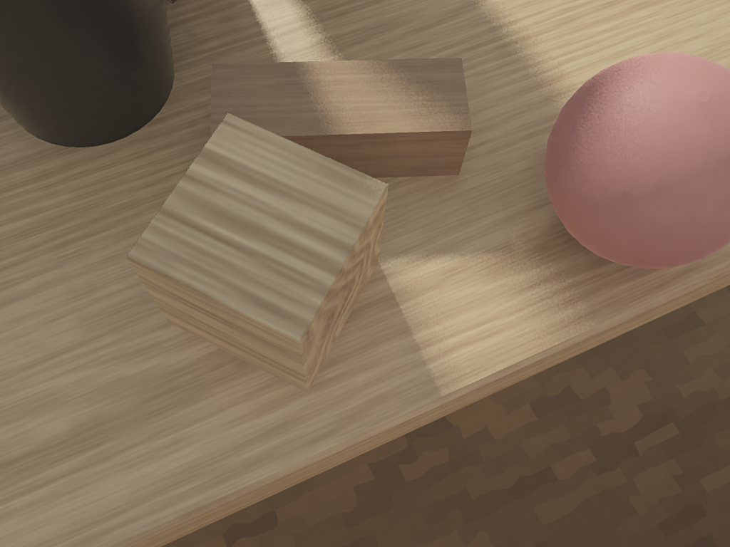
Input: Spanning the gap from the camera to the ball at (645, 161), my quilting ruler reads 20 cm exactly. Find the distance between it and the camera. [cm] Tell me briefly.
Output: I'll go with the given 20 cm.
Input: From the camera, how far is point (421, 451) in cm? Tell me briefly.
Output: The camera is 109.6 cm from point (421, 451).
